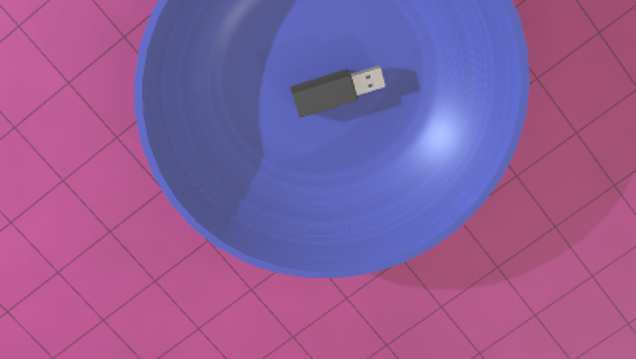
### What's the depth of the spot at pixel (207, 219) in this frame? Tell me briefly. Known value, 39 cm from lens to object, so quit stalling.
According to the information above, 39 cm.

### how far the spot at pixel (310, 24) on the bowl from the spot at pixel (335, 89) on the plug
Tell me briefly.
I get 2.9 cm.

